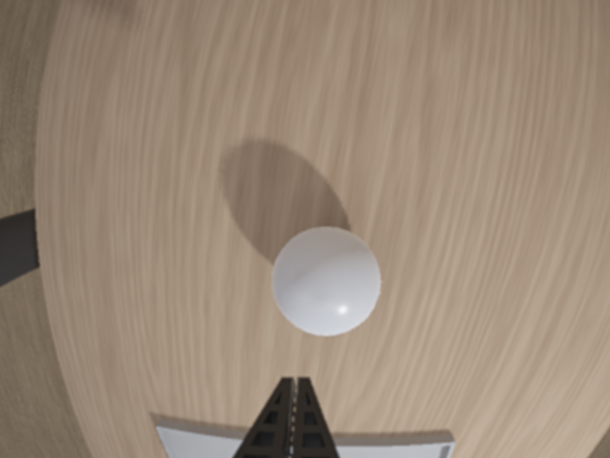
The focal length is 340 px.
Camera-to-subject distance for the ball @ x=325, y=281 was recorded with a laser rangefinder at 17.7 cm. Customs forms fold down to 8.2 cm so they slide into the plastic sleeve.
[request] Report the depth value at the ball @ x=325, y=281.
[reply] 17.7 cm
